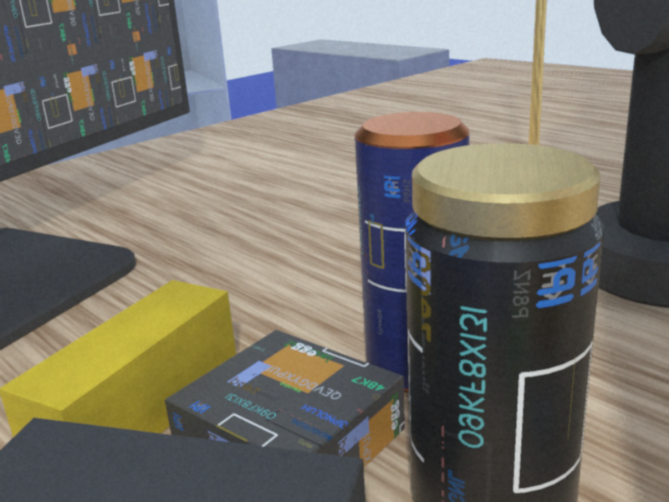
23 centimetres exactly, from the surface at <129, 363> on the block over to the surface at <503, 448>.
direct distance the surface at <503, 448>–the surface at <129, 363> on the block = 23 centimetres
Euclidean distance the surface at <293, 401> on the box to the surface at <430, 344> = 12.6 centimetres
